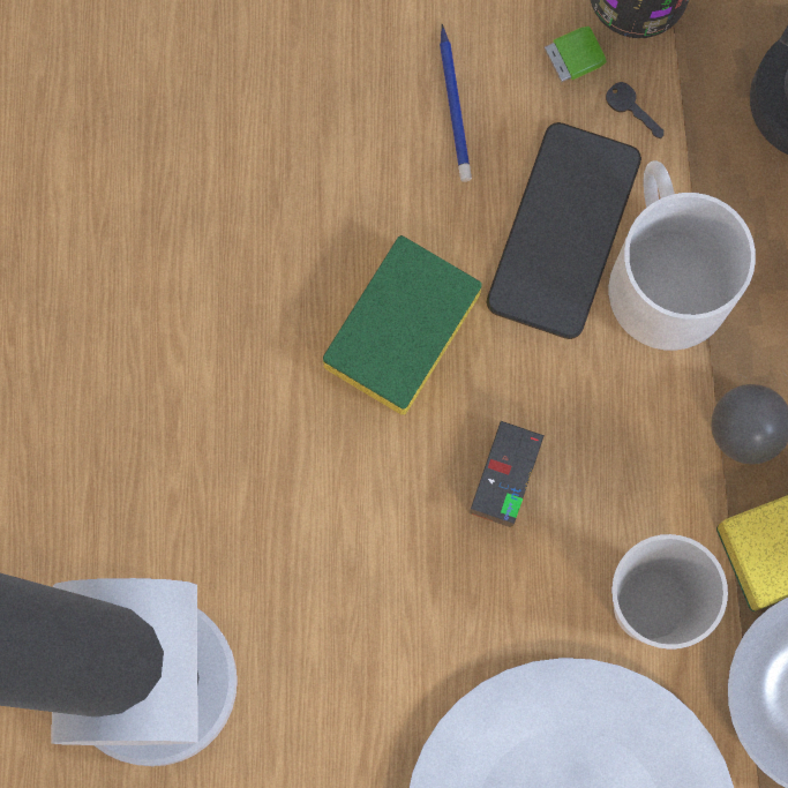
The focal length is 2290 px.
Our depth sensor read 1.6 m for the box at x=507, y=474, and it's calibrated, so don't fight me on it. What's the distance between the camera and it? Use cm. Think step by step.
Depth ≈ 160.0 cm (from the question)
No estimate is needed, so the answer is 160.0 cm.
